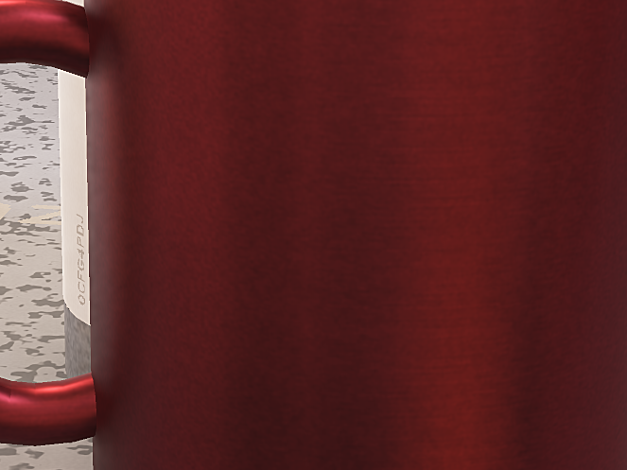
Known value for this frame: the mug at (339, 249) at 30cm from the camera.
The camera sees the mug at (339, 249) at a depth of 30cm.
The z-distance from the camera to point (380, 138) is 29cm.
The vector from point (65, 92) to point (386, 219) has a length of 13cm.
